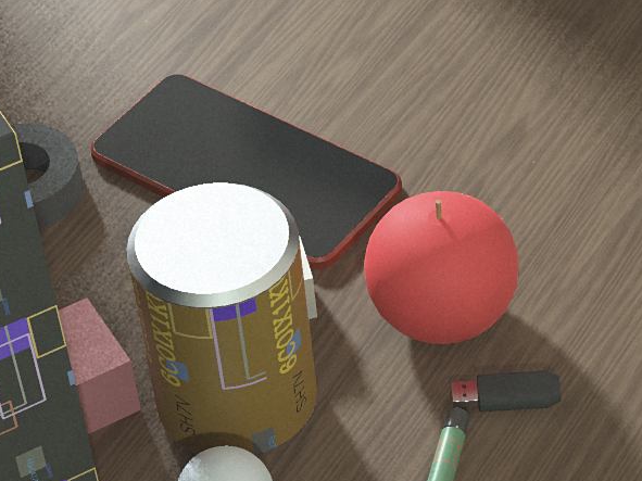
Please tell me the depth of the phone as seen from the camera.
~1156 mm
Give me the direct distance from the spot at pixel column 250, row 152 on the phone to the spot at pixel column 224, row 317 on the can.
~215 mm
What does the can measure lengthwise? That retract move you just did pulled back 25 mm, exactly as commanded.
~119 mm
